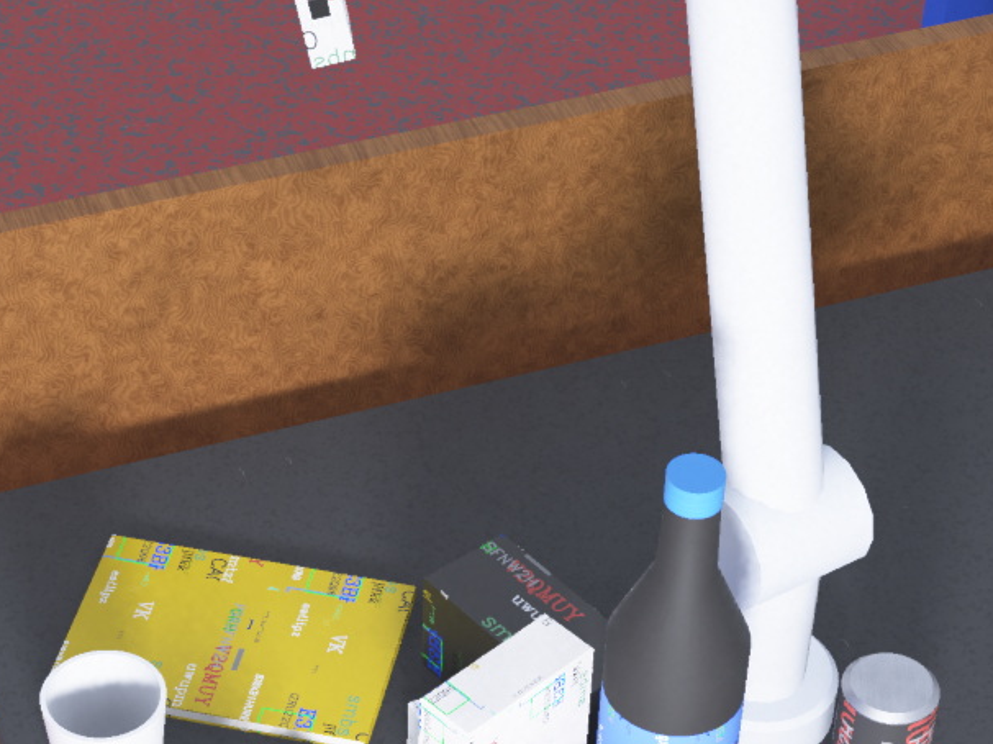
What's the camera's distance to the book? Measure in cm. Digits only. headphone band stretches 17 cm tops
174
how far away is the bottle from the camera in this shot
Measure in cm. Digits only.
147
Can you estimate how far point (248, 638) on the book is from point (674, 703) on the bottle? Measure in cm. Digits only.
35
